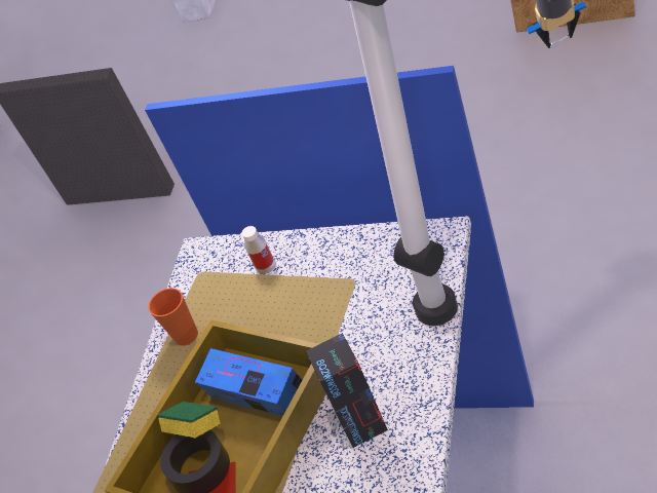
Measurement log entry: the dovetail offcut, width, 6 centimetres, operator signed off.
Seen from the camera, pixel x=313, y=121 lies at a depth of 206 centimetres.
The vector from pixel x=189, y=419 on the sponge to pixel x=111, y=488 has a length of 18 centimetres.
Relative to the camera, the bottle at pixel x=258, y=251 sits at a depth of 202 centimetres.
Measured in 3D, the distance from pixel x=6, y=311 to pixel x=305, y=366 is 204 centimetres.
